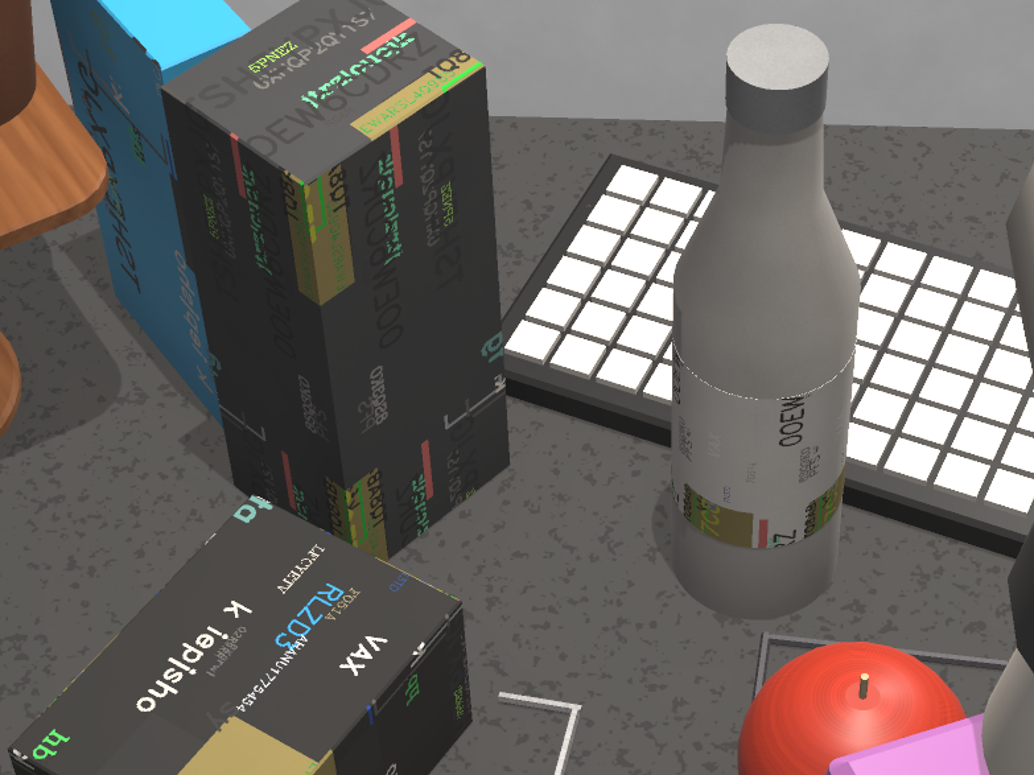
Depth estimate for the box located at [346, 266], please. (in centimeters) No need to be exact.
Somewhere near 80 centimeters.
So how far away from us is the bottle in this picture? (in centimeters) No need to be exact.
Roughly 80 centimeters.
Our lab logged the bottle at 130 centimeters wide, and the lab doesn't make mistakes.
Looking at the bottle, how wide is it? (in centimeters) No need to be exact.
It looks closer to 6 centimeters, so I'd double-check that 130 centimeters.
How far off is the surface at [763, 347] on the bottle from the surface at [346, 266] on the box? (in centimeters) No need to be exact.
They're about 13 centimeters apart.
